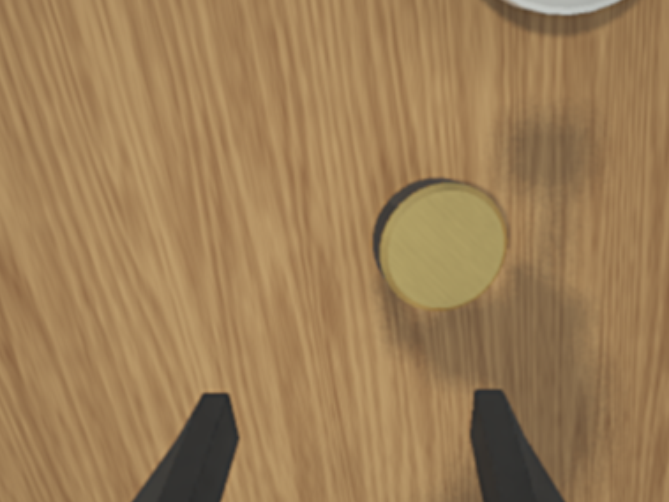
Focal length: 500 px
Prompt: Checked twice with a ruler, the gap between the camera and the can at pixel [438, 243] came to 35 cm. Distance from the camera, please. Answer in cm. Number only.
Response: 35

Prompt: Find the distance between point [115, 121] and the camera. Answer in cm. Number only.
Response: 34.1

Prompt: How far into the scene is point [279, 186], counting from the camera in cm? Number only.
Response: 36.5

